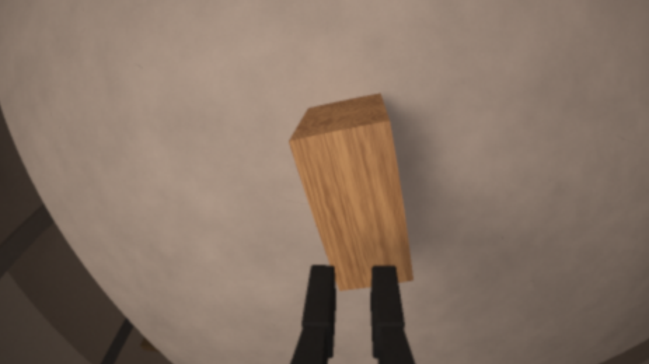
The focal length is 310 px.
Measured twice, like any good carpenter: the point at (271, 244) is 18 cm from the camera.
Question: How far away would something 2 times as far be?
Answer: 36 cm

